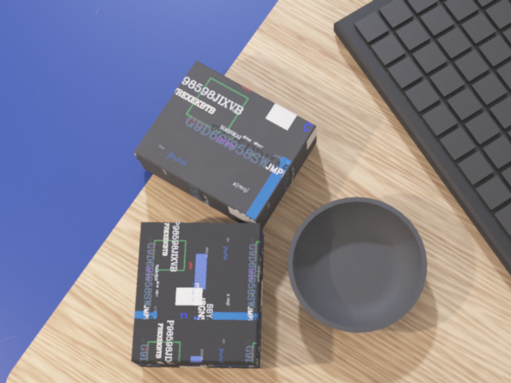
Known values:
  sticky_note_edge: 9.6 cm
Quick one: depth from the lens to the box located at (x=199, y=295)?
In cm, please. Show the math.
Real span: about 7.1 cm
Edges: (136, 293), (262, 297)
Span in the image = sqrt((262 - 136)^2 + (297 - 293)^2) = 126 px
Focal length: about 840 px
Distance from the camera = focal length * real span / span in the image = 840 * 7.1 / 126 = 47.3 cm
